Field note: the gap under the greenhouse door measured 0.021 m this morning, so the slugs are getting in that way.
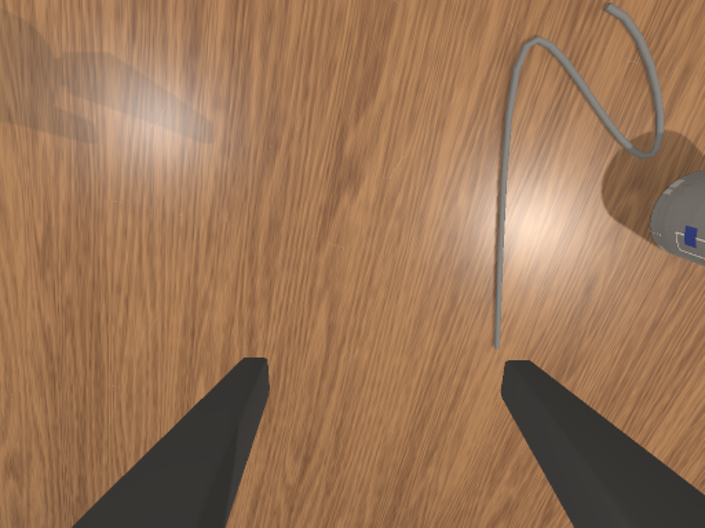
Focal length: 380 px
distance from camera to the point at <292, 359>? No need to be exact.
approx. 0.37 m
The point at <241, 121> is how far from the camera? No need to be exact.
approx. 0.3 m
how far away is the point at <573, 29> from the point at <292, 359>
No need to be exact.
approx. 0.36 m
